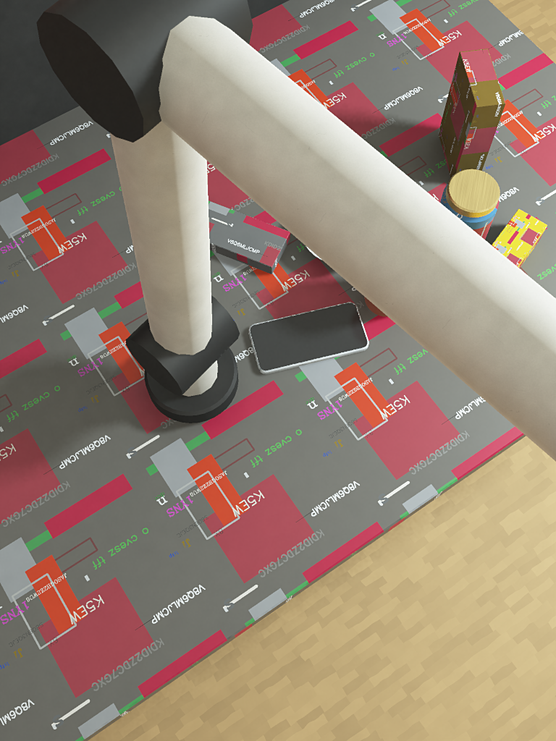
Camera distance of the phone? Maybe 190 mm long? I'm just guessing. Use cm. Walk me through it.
True size ≈ 15.2 cm
Edges: (253, 350), (362, 324)
Size in pixels = √((362 - 253)² + (350 - 324)²) = 112 px
Focal length ≈ 850 px
Depth = focal length × true size / size in pixels = 850 × 15.2 / 112 = 115.4 cm
